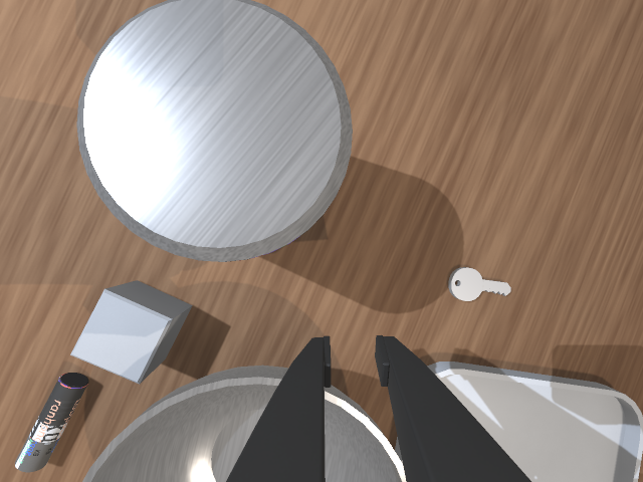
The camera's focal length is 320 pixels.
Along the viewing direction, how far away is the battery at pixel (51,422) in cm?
~16.8 centimeters
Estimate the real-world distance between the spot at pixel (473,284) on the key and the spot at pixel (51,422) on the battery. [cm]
~25.4 centimeters
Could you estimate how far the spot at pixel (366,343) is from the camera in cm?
~20 centimeters
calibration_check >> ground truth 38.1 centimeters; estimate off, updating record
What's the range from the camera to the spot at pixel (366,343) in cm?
38.1 centimeters
